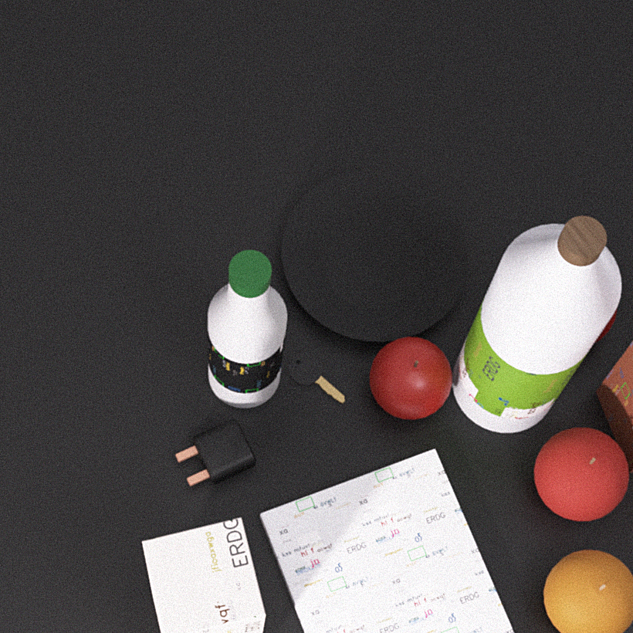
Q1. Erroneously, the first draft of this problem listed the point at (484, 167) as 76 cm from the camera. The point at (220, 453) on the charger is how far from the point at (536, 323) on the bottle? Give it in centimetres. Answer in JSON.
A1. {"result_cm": 30.8}

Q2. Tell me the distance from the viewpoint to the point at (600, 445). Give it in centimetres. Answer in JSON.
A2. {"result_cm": 125.3}

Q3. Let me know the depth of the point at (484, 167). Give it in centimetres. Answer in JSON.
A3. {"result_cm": 140.7}

